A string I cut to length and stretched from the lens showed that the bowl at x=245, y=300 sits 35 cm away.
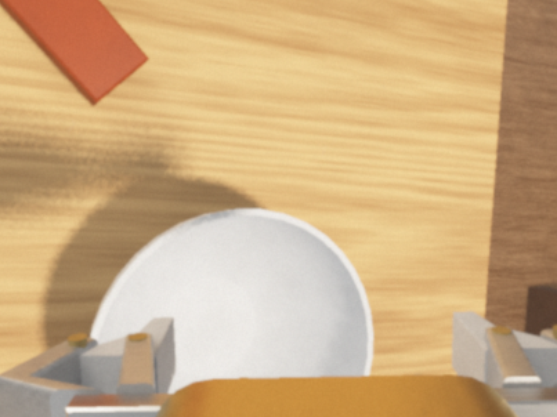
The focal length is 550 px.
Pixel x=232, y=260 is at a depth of 34.1 cm.
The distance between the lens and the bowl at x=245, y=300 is 35 cm.
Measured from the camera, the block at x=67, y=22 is 27.9 cm away.
